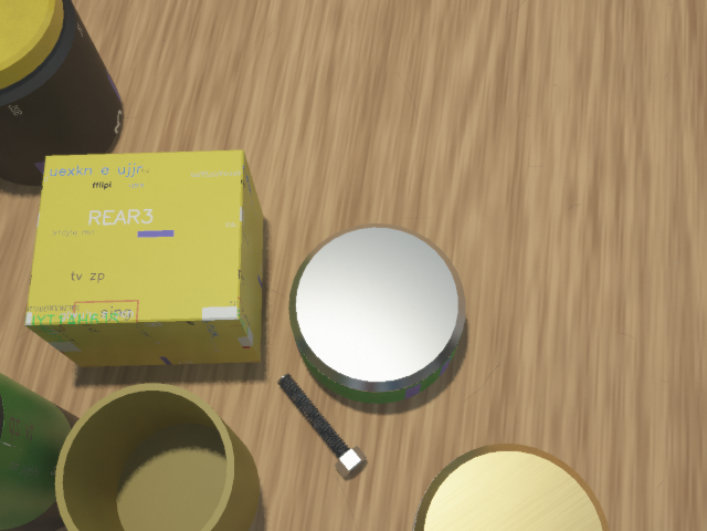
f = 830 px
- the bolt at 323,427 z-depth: 398 mm
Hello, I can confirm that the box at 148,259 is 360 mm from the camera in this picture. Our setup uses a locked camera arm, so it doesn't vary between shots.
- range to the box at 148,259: 360 mm
